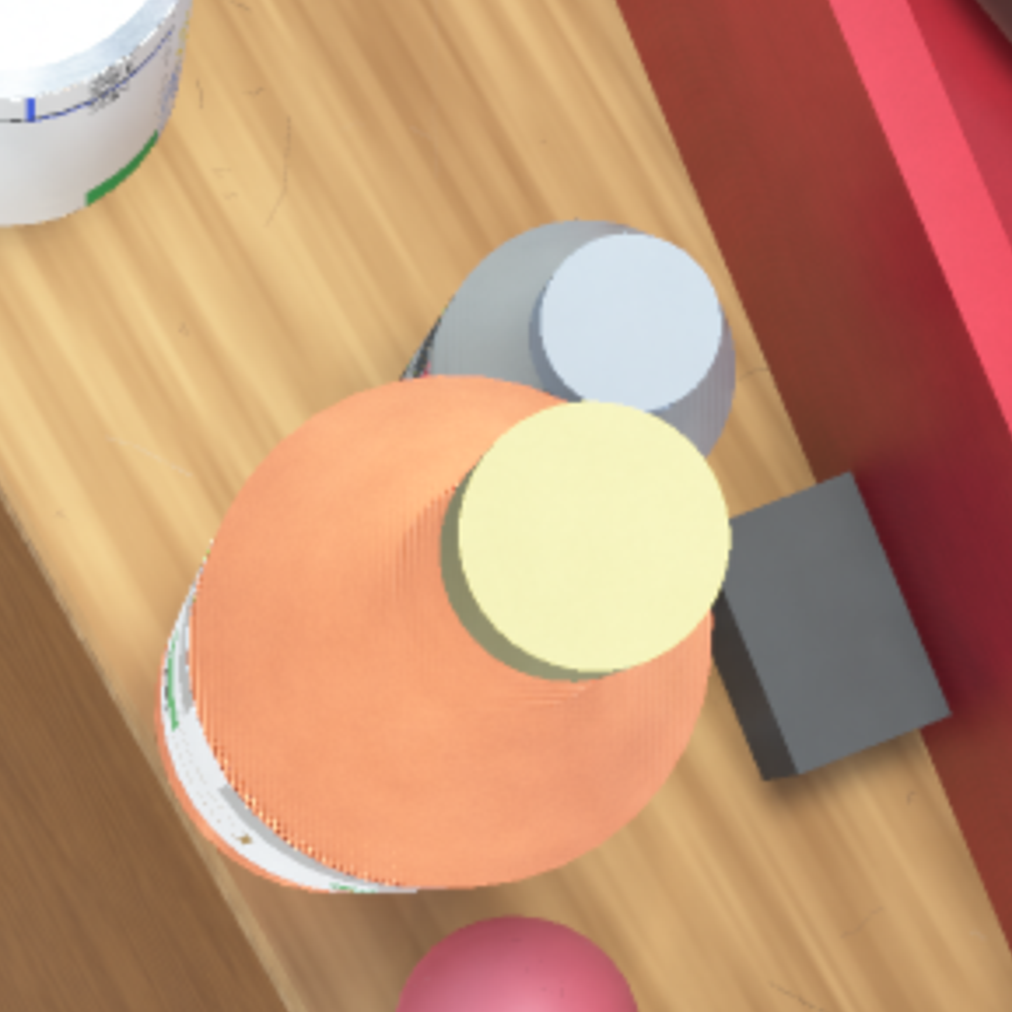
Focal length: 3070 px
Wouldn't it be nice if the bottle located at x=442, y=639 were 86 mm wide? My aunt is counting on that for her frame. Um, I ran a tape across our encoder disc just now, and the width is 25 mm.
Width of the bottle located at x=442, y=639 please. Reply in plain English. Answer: I'd put it at 76 mm.
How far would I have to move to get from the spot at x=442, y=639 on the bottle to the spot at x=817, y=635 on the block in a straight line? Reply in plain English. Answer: They're about 258 mm apart.
